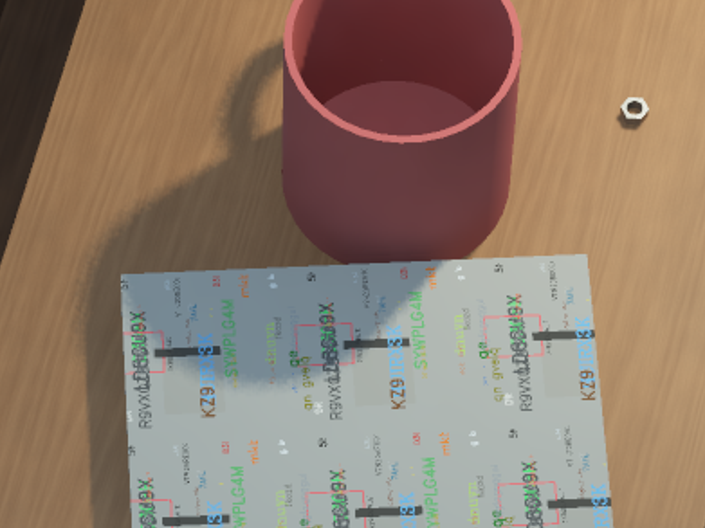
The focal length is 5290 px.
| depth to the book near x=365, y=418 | 2 m |
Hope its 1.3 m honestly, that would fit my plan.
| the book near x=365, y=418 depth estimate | 2 m |
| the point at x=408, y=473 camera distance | 2 m |
